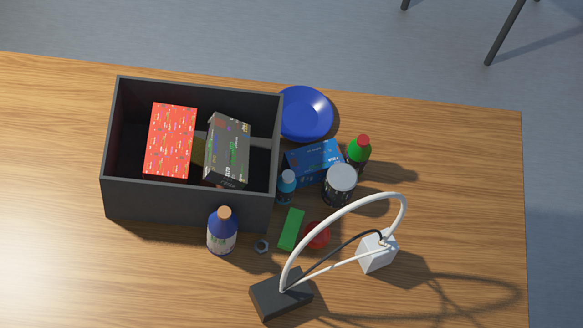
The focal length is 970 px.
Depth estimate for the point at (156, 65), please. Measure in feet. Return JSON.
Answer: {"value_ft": 11.4}
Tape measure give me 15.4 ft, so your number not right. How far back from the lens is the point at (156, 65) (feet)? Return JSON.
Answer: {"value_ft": 15.4}
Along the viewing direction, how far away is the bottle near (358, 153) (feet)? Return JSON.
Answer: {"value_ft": 10.1}
